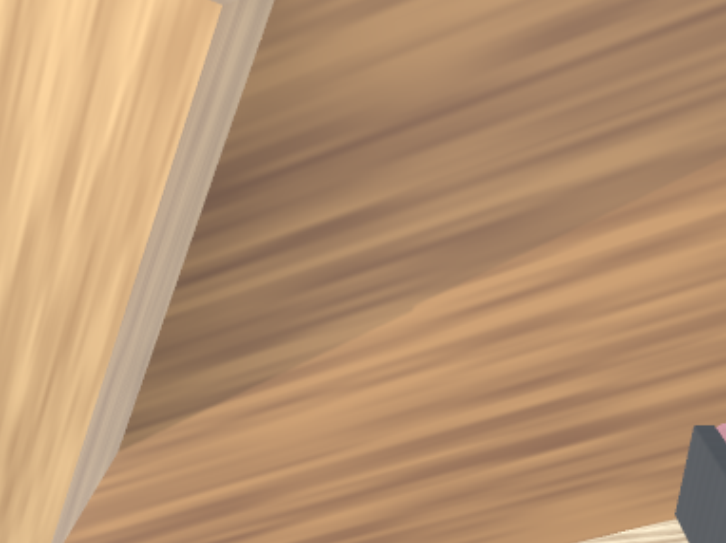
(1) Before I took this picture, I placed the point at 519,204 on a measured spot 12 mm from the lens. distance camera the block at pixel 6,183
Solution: 9.2 centimetres
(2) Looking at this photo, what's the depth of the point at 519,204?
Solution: I think there's been a mix-up: it looks like 12.3 centimetres, not 12 mm.
